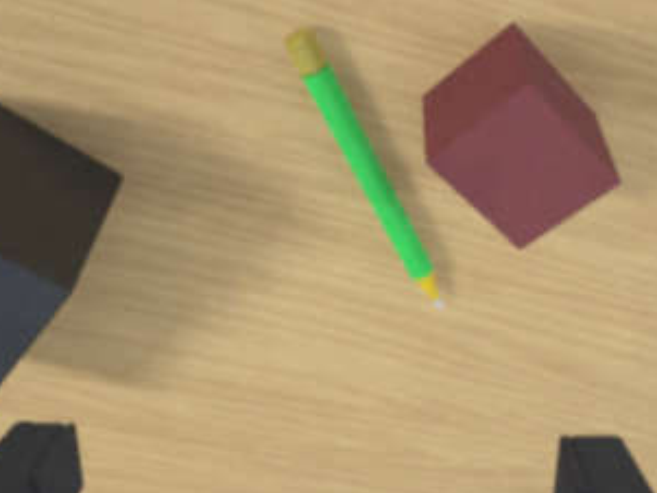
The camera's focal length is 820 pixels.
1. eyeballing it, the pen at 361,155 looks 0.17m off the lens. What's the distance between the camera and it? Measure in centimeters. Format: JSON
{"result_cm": 25.1}
